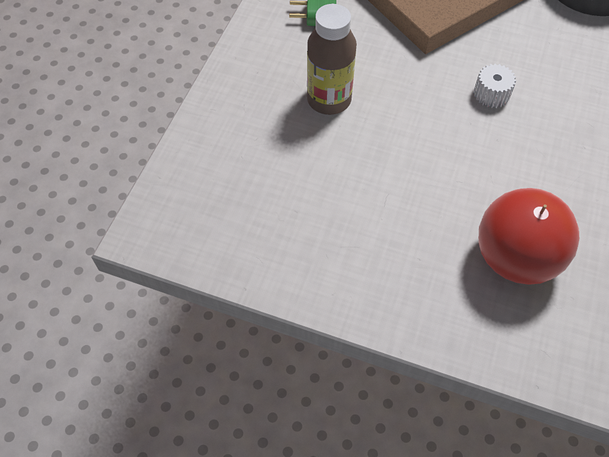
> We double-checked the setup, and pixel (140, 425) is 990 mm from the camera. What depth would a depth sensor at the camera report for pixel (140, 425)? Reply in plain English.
Relative to the camera, pixel (140, 425) sits at a depth of 990 mm.
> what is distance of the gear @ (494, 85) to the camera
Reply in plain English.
The distance from the camera to the gear @ (494, 85) is 512 mm.
